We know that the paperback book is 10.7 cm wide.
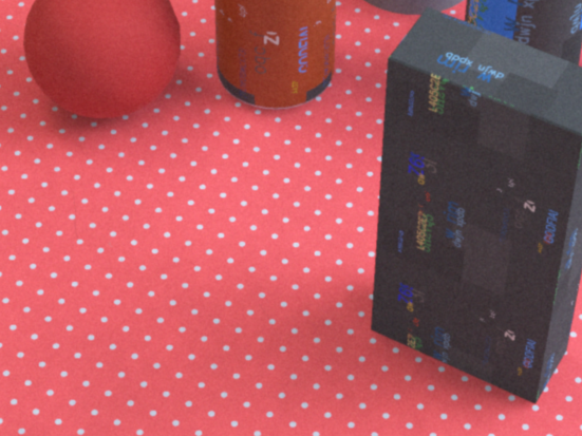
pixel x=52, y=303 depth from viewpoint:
94.1 cm
